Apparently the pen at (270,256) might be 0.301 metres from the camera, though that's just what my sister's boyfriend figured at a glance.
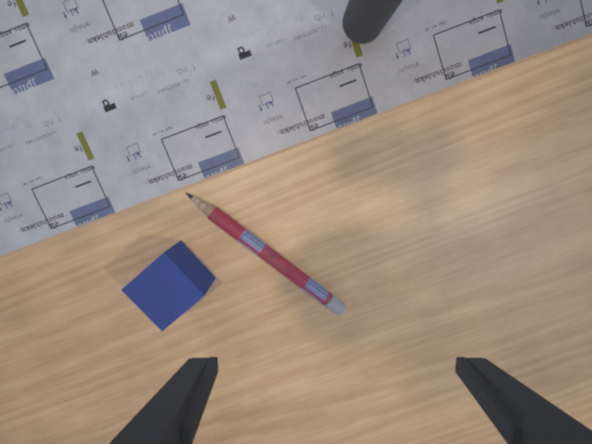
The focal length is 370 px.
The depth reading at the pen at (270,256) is 0.242 metres.
